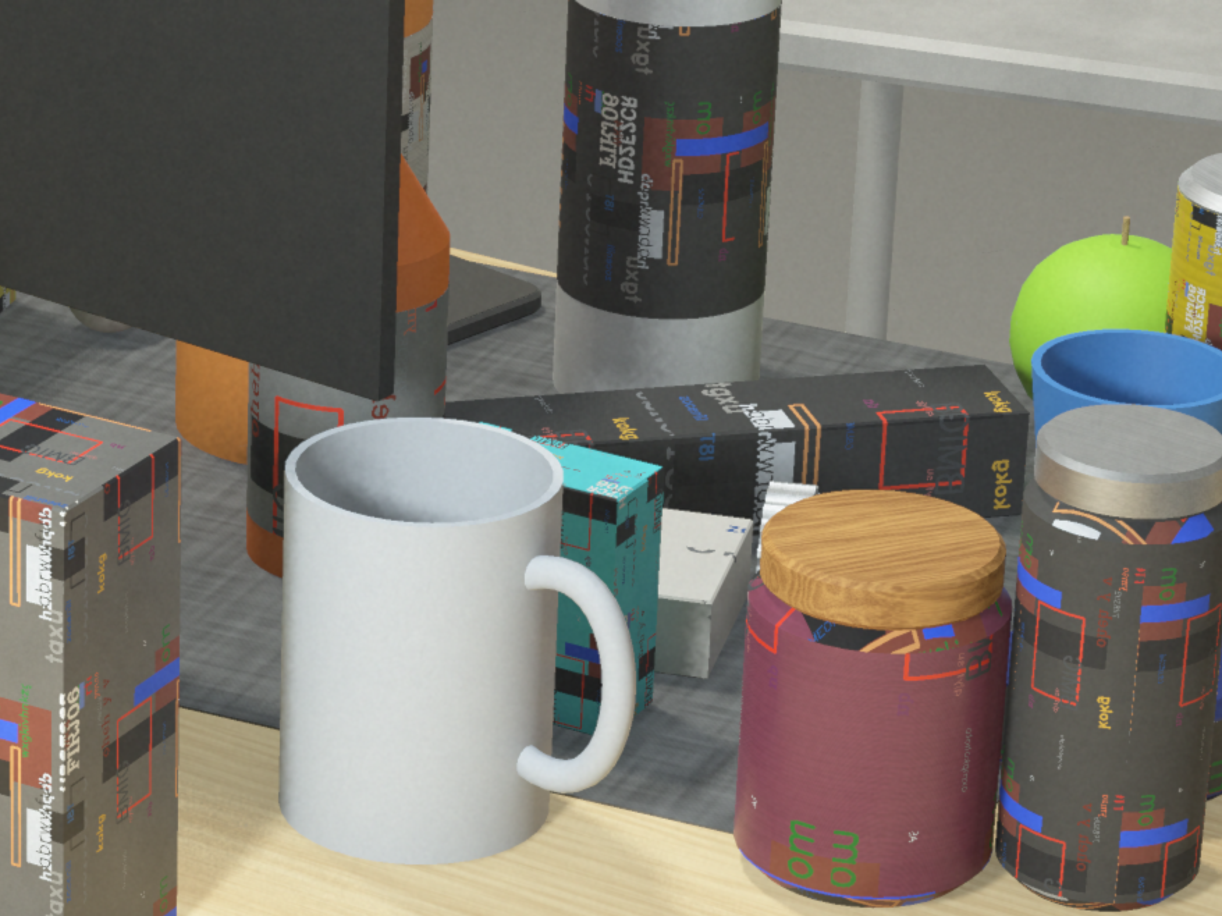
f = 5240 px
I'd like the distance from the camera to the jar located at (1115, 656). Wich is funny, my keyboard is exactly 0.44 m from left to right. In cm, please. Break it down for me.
True size ~ 6.1 cm
Edges: (1010, 649), (1218, 666)
Size in the image = sqrt((1218 - 1010)**2 + (666 - 649)**2) = 209 px
Depth = focal length * true size / size in the image = 5240 * 6.1 / 209 = 152.9 cm
